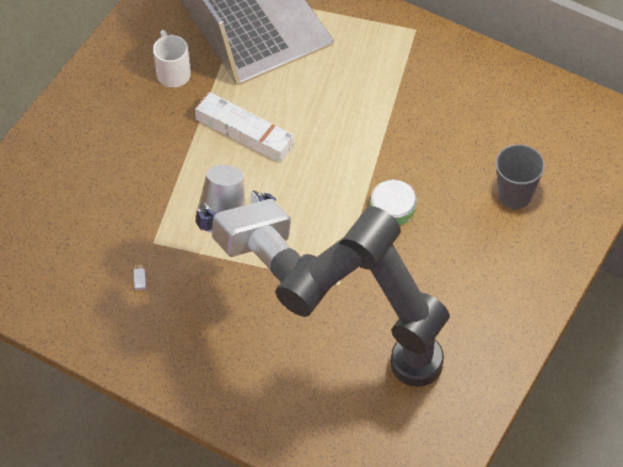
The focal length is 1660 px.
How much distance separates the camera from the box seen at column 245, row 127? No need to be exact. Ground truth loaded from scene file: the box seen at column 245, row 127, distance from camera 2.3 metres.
2.3 metres.

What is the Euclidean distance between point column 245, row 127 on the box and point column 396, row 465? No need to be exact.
0.5 metres.

